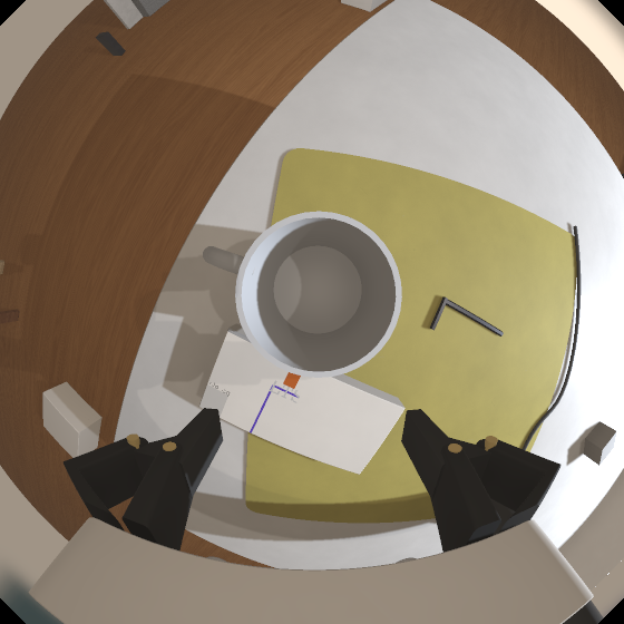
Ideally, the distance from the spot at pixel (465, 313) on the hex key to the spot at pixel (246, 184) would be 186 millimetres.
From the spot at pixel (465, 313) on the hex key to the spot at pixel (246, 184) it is 224 millimetres.
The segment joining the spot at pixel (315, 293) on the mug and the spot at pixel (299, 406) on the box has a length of 91 millimetres.
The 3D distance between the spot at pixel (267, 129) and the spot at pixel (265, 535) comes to 459 millimetres.
